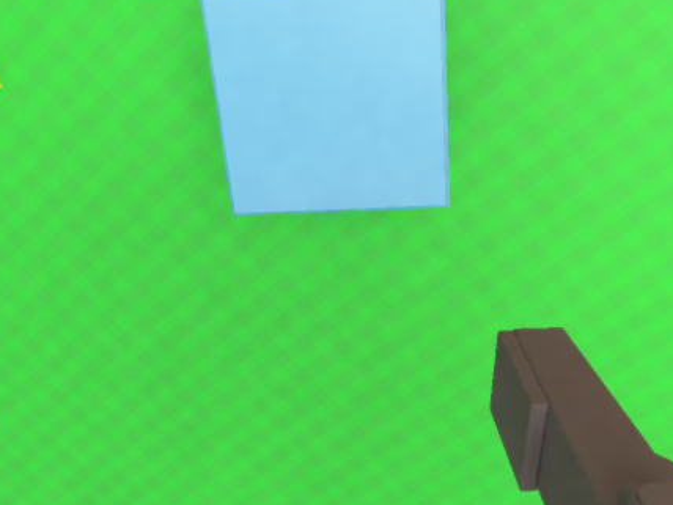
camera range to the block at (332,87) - 0.184 meters
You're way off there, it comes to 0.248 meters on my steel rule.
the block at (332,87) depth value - 0.248 meters
